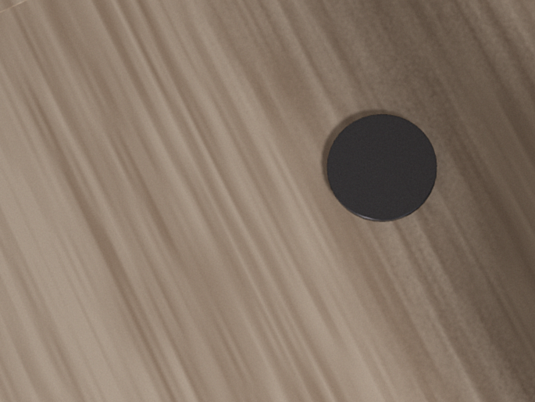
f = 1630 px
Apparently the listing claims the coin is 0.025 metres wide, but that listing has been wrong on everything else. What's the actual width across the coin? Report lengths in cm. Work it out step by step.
Depth ≈ 37.4 cm
Edges: (326, 168), (436, 168)
Size in the image = 436 − 326 = 110 px
Physical size = depth × size in the image ÷ focal length = 37.4 × 110 ÷ 1630 = 2.5 cm
